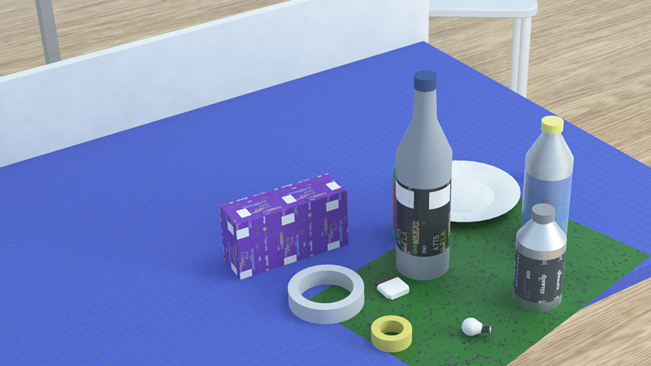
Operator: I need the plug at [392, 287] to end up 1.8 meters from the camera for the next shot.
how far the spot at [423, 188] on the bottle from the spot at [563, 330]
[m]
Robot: Approximately 1.3 meters.
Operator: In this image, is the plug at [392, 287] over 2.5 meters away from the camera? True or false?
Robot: False.
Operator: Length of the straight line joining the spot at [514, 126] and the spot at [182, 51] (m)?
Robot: I get 0.6 meters.
